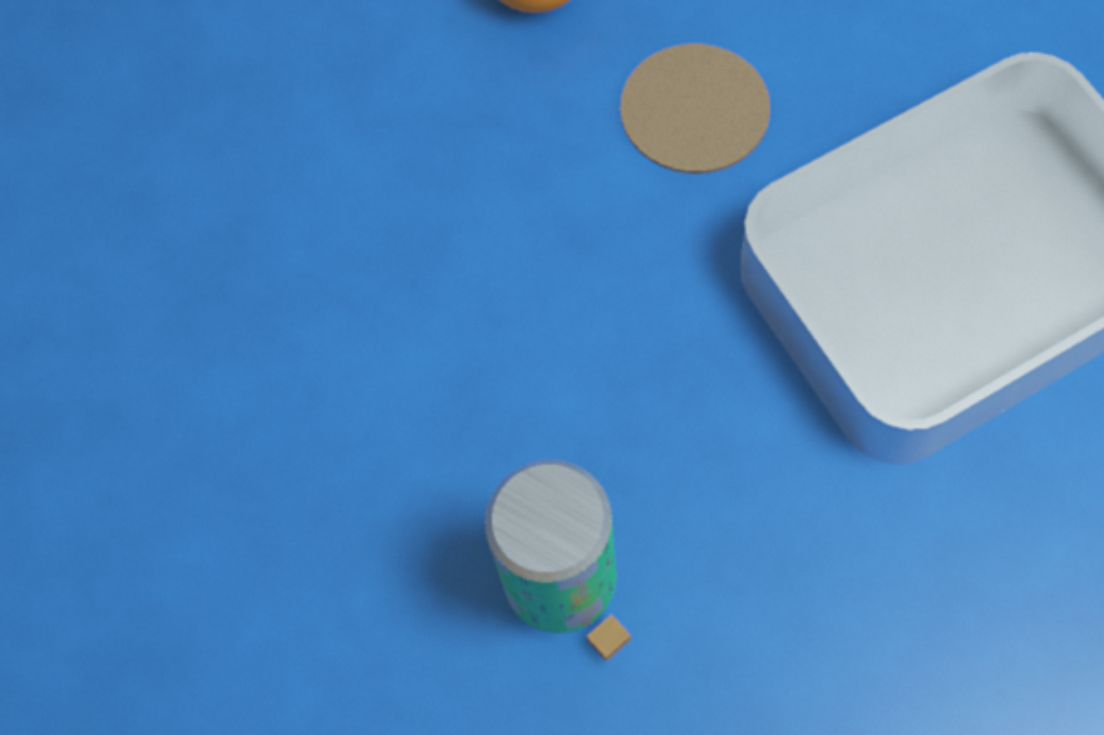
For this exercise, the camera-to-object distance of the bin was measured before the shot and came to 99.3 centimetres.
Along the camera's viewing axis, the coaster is 104.1 centimetres out.
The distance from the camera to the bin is 99.3 centimetres.
